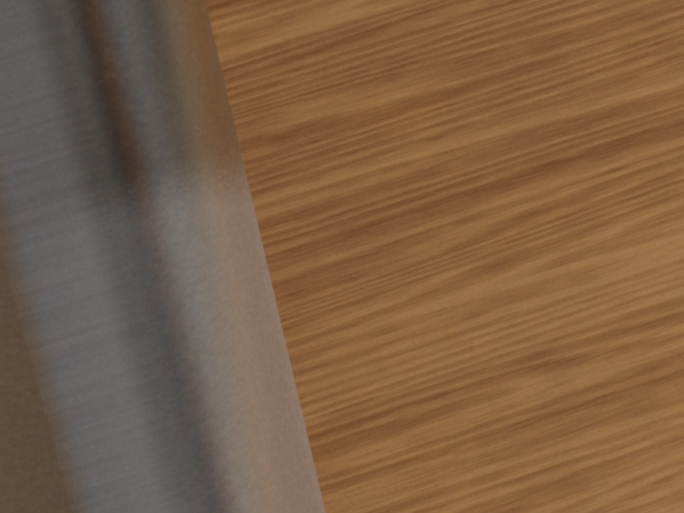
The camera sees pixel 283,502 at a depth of 15 inches.
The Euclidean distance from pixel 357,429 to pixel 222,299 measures 15 inches.
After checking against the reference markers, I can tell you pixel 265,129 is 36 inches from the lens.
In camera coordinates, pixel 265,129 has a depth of 36 inches.
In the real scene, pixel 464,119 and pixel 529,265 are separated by 3 inches, point to point.
